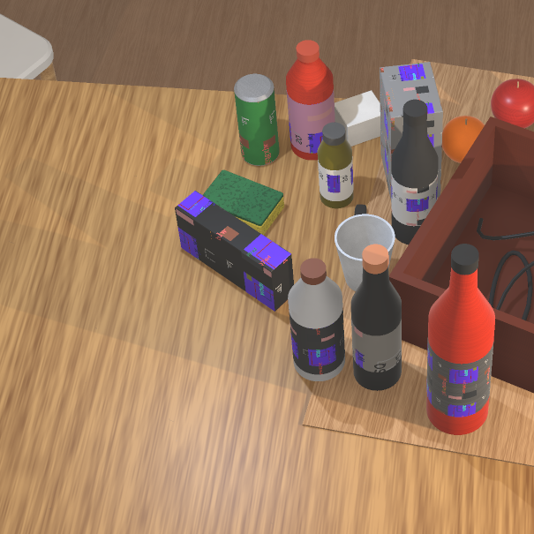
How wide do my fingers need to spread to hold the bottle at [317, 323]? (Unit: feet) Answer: My estimate is 0.2 feet.
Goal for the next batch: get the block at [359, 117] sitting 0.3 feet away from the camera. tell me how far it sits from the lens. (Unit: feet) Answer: Looks like 7.2 feet.
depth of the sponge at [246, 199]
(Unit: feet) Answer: About 6.9 feet.
